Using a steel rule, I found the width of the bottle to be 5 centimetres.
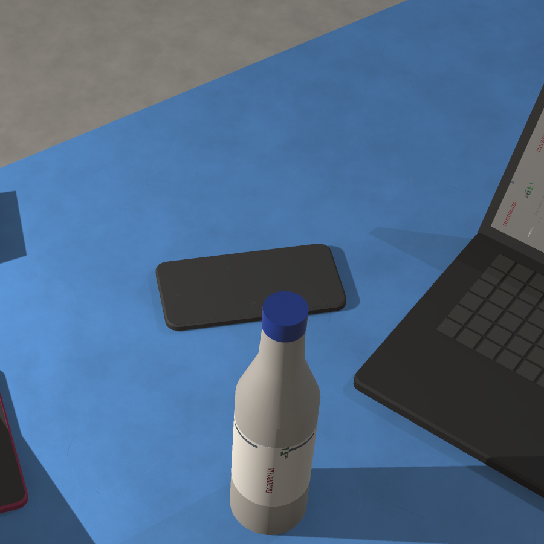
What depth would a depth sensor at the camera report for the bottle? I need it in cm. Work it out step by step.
Physical span ≈ 5.0 cm (from the question)
Edges: (234, 410), (318, 415)
Apparent span = √((318 - 234)² + (415 - 410)²) = 84 px
Focal length ≈ 1360 px
Depth = focal length × physical span / apparent span = 1360 × 5.0 / 84 = 81.0 cm
